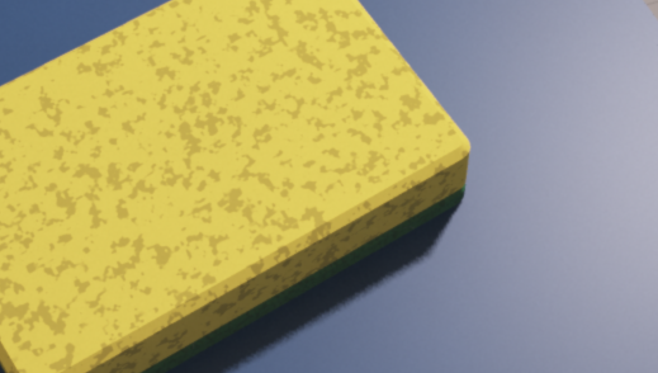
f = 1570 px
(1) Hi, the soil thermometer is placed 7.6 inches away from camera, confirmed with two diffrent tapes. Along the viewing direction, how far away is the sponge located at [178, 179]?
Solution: 13.8 inches
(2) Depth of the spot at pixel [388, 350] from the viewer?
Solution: 14 inches
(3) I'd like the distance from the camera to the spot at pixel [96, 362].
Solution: 13 inches
